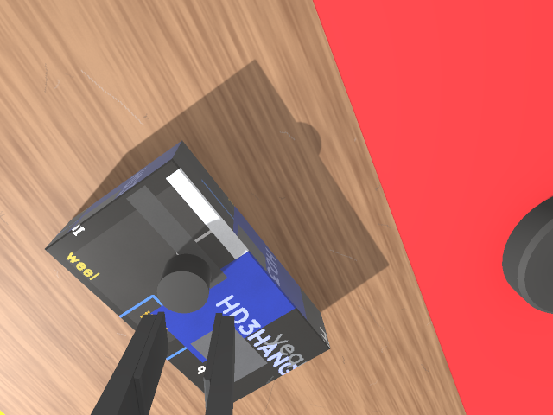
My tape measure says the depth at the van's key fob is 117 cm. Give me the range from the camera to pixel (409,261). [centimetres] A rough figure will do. Roughly 28 cm.
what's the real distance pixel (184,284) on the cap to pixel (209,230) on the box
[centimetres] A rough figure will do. Roughly 3 cm.
